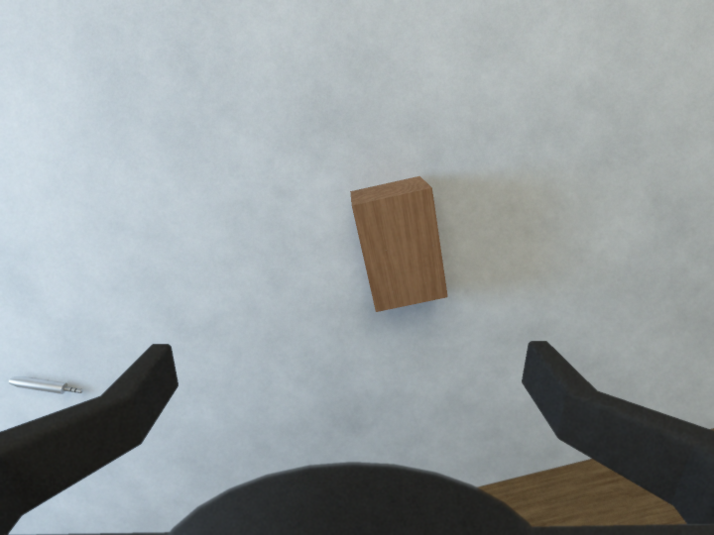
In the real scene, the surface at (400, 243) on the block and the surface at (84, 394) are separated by 29.4cm, point to point.
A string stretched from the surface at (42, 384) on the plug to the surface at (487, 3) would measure 42.2cm.
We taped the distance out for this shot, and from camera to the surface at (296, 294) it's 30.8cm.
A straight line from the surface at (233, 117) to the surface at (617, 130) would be 25.2cm long.
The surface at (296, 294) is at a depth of 30.8cm.
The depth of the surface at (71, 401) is 33.8cm.
